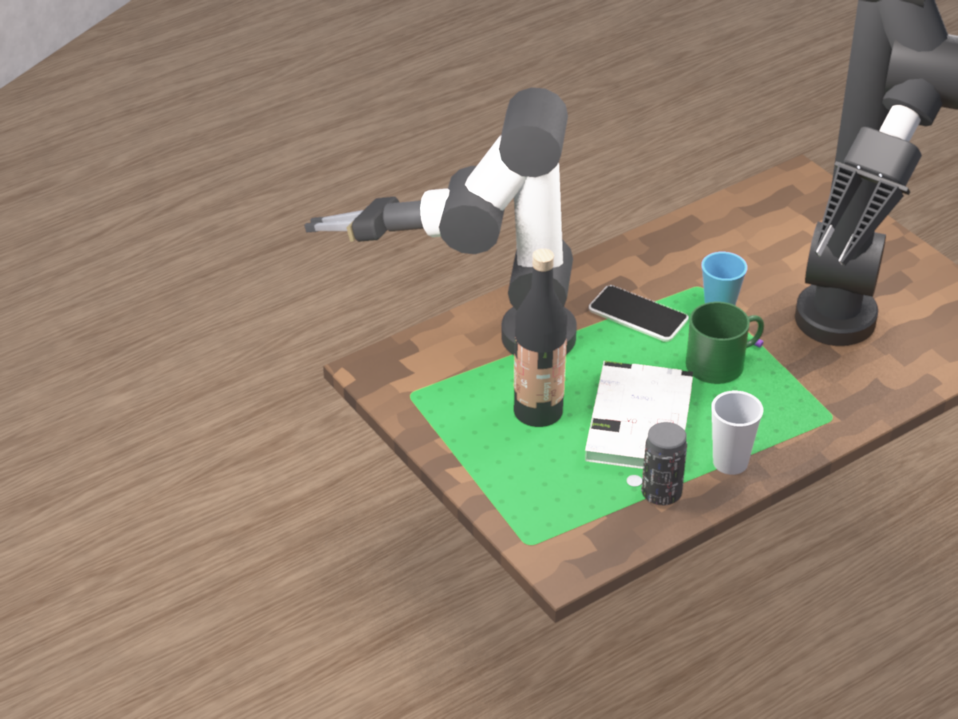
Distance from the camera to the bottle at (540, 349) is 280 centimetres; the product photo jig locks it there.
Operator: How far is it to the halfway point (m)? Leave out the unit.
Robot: 1.4
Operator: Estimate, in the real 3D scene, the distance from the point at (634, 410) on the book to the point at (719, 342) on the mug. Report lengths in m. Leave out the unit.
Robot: 0.17
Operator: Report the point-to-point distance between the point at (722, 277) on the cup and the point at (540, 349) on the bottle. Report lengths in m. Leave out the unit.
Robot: 0.46
